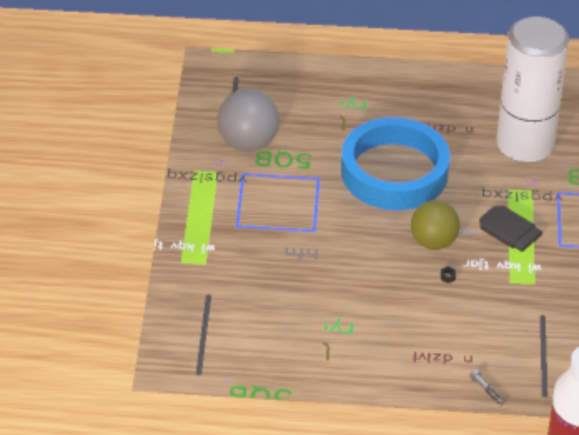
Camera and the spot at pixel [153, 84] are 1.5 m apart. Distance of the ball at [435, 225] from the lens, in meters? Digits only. 1.37
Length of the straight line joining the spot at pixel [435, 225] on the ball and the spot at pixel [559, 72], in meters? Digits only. 0.13
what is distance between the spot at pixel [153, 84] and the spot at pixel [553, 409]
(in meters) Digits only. 0.41
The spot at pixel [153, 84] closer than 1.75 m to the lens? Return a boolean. true
